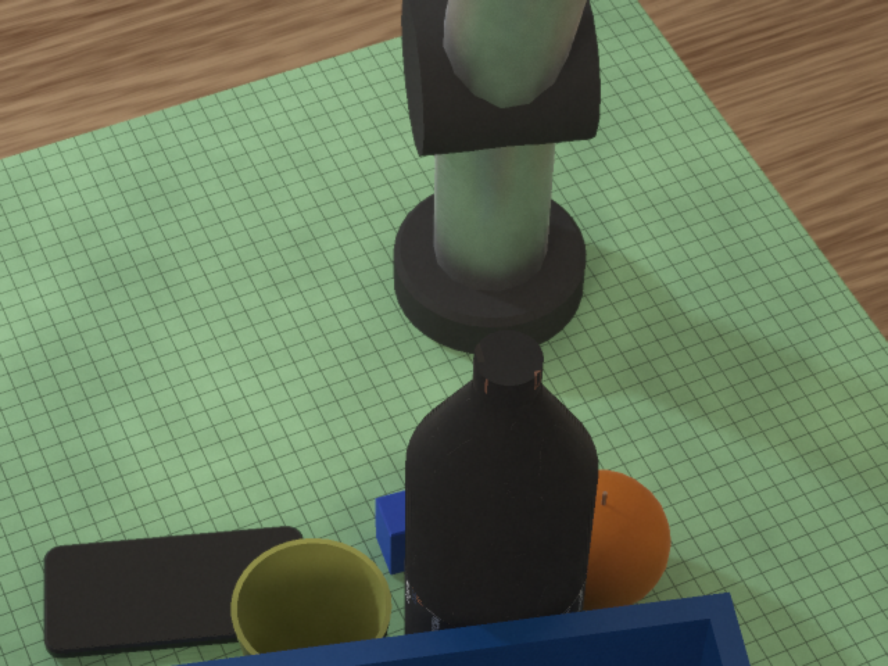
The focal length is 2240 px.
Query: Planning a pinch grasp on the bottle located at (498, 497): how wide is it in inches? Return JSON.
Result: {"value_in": 3.4}
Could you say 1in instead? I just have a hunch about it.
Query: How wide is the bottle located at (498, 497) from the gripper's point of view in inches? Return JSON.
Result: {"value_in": 3.4}
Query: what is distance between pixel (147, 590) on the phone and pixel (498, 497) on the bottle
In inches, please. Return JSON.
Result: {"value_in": 12.7}
